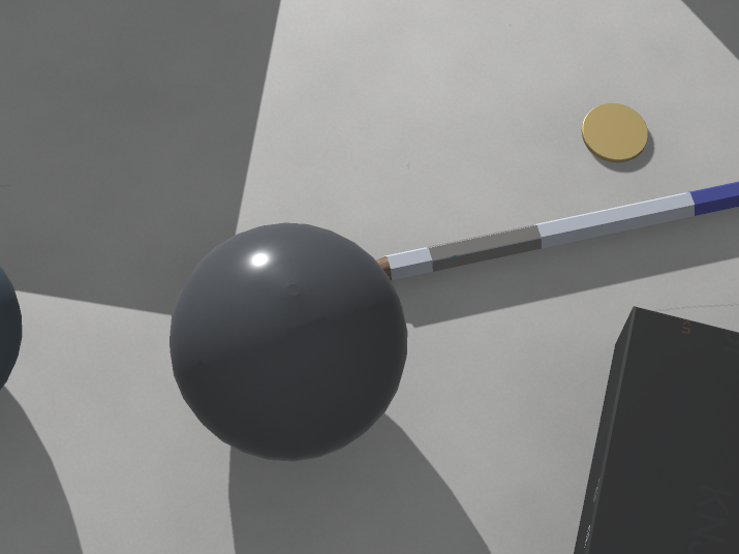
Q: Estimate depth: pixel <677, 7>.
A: approx. 61.8 cm
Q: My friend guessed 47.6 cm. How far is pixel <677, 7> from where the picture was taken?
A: approx. 61.8 cm
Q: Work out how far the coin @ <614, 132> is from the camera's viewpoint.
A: approx. 59.2 cm
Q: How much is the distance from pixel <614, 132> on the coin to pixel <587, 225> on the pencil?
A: approx. 3.9 cm
